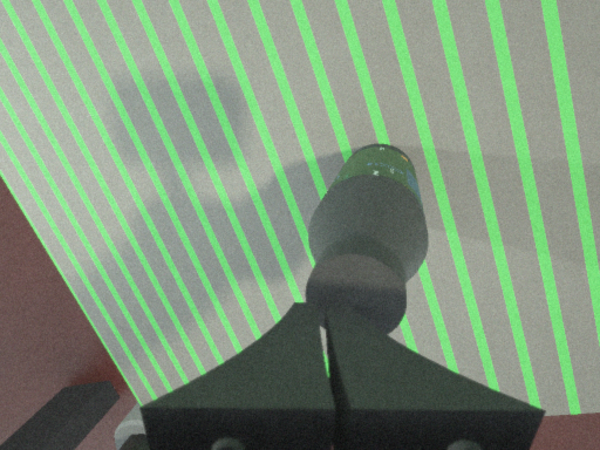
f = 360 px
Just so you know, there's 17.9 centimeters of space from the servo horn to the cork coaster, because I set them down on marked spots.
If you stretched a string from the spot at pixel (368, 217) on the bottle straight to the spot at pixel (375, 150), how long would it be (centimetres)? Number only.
9.2
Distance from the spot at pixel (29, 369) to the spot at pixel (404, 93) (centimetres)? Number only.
206.1
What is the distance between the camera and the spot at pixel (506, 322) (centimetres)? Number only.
25.2
